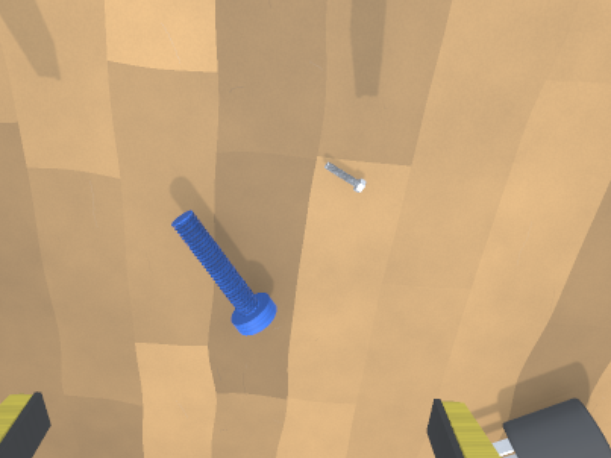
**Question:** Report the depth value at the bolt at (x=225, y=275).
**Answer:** Roughly 17 cm.

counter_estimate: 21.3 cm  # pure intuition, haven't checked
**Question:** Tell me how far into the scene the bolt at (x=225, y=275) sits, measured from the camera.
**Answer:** It's 17 cm away.

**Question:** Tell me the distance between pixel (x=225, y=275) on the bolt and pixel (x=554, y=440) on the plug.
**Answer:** The distance is about 16.5 cm.

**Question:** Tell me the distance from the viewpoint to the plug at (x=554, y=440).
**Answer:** The plug at (x=554, y=440) sits about 20 cm away.

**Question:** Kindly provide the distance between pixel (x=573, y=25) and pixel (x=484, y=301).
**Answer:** About 10.8 cm apart.

